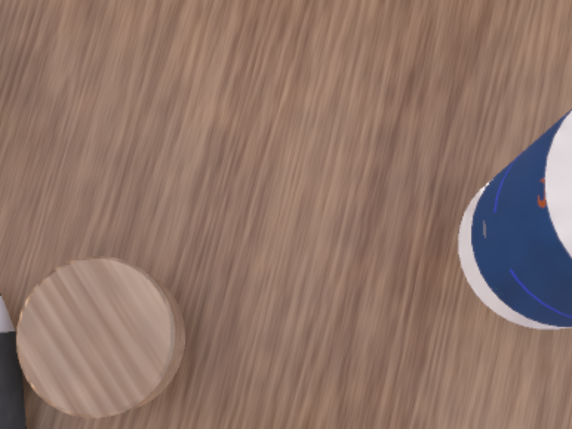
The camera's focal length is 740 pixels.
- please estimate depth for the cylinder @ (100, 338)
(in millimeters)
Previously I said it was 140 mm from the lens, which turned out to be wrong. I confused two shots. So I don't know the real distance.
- About 184 mm.
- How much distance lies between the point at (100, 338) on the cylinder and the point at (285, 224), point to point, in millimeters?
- About 61 mm.
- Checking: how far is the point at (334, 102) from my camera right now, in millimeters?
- About 219 mm.
